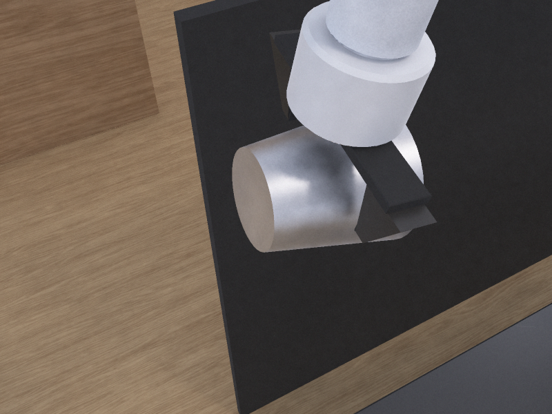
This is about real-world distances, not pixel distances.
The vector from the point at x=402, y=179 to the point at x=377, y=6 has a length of 0.078 m.
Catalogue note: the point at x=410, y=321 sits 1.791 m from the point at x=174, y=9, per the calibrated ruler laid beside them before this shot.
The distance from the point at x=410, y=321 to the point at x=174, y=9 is 1.791 m.
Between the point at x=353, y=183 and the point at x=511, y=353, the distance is 0.457 m.
